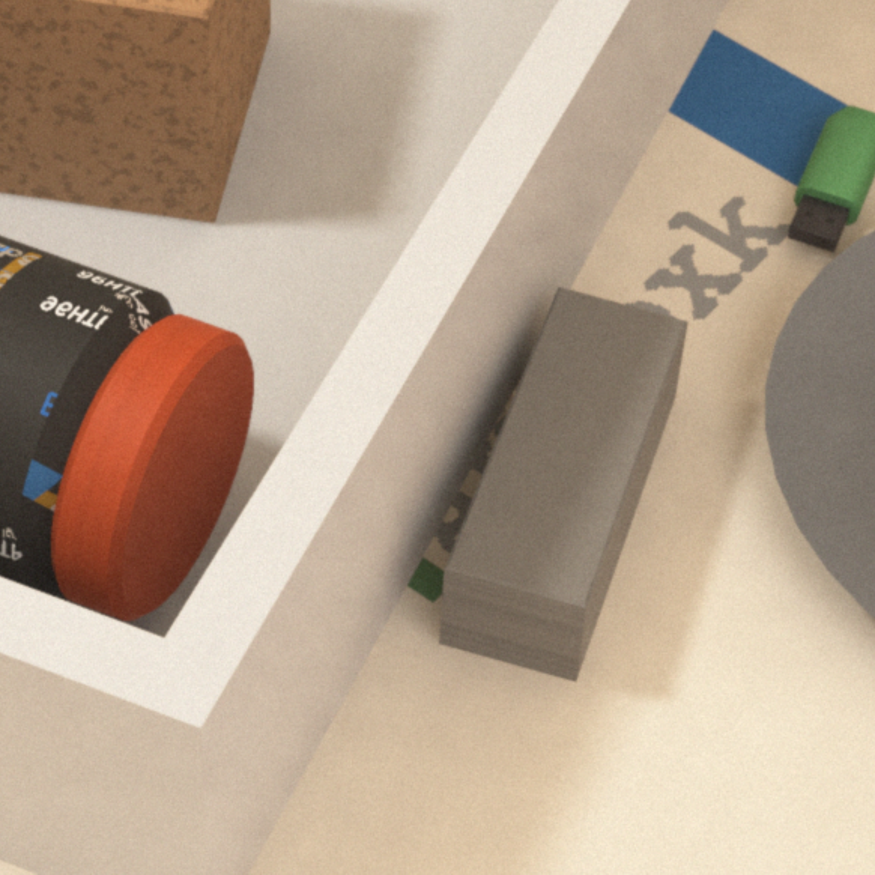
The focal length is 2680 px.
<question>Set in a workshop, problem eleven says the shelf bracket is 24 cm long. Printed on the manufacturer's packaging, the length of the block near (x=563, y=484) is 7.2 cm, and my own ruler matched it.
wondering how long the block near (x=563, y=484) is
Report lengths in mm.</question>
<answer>It's 72 mm long.</answer>
